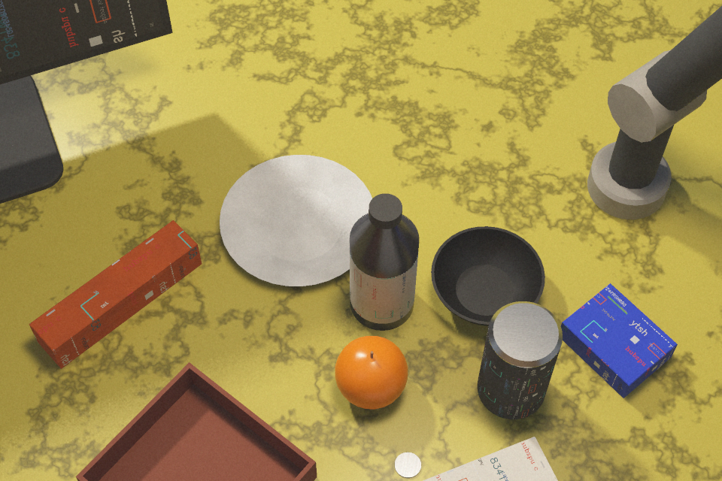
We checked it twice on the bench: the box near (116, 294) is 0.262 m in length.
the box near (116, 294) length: 0.262 m.
